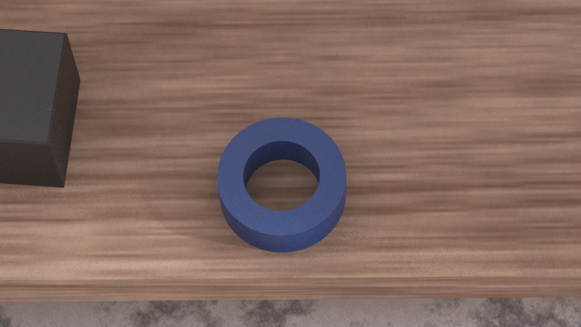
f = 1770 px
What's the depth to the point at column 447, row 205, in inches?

About 29.5 in.

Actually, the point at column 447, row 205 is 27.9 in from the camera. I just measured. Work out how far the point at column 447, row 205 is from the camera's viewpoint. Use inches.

27.9 in.

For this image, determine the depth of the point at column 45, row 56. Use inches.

About 27.3 in.

